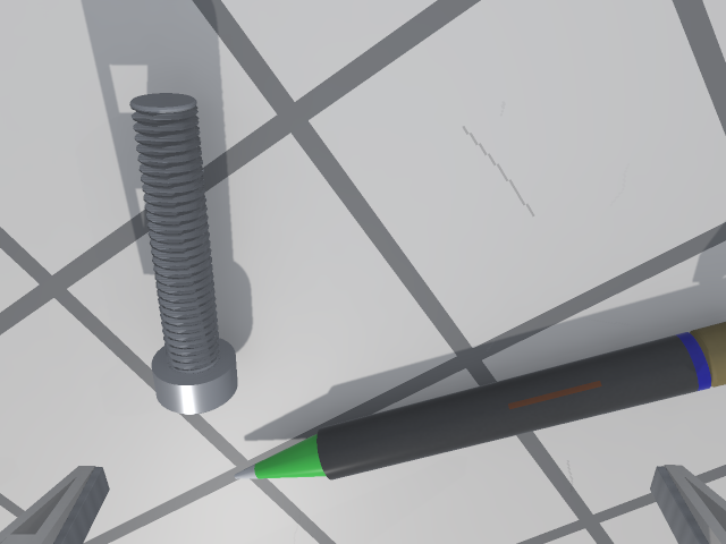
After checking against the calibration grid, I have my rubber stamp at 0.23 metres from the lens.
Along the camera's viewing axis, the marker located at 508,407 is 0.11 metres out.
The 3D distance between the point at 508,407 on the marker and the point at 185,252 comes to 0.07 metres.
